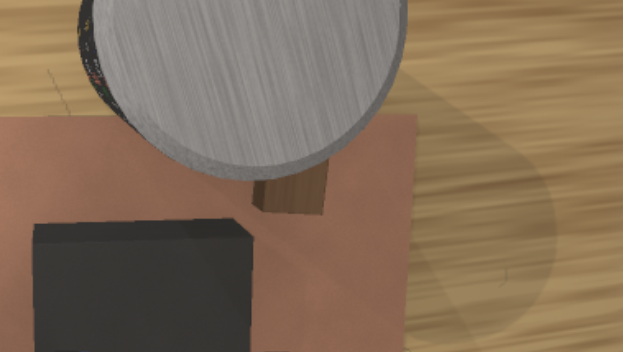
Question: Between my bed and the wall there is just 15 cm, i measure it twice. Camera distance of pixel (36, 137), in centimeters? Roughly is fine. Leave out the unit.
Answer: 25

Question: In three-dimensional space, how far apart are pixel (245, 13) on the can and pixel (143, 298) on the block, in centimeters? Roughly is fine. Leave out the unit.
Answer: 12

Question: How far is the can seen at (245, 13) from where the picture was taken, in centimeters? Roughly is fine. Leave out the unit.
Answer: 16

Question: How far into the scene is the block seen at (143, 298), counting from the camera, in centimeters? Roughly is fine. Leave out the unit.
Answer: 24

